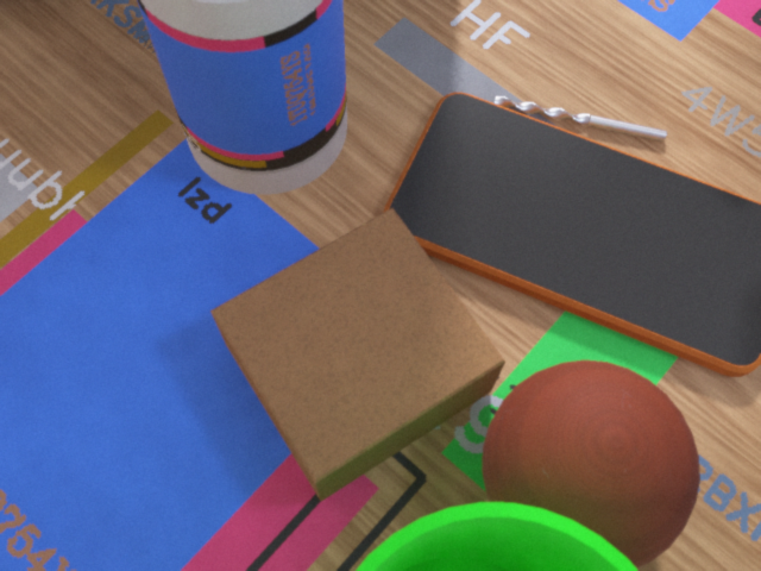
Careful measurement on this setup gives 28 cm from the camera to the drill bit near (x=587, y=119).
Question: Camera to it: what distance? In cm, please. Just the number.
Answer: 28

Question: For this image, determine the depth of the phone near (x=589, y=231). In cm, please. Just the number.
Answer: 25.9

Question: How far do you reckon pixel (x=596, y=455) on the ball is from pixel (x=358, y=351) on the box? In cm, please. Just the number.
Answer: 6.6

